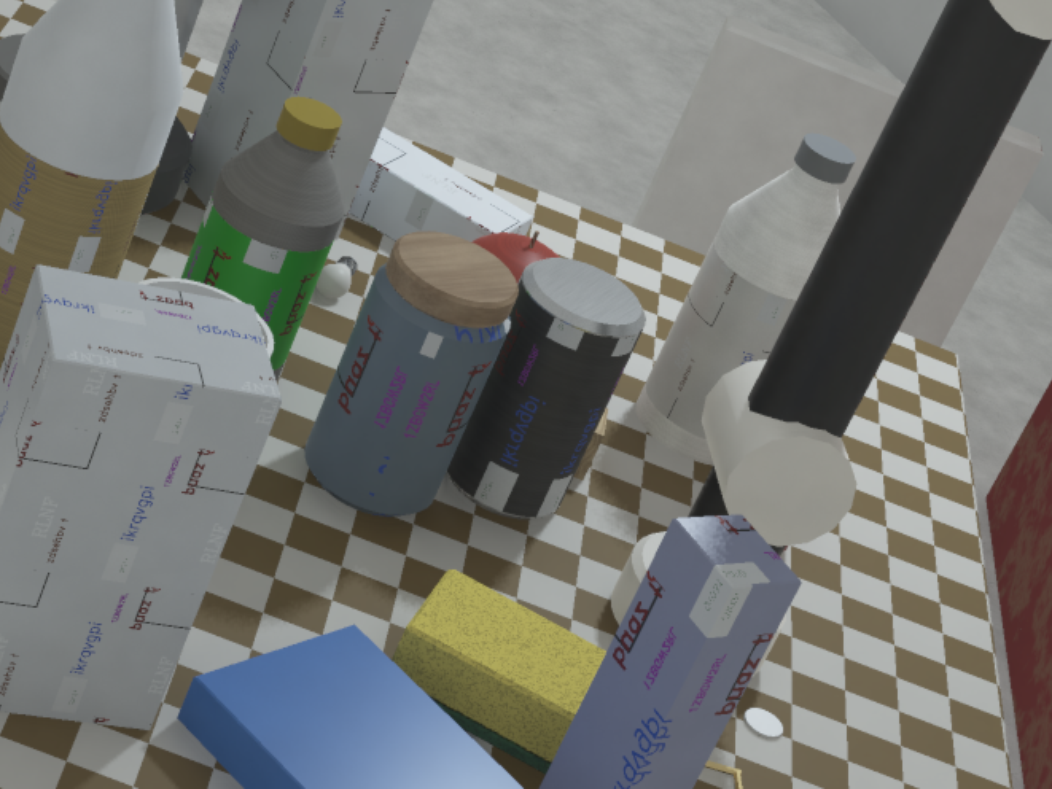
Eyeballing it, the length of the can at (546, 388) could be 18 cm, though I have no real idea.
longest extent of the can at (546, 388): 13 cm
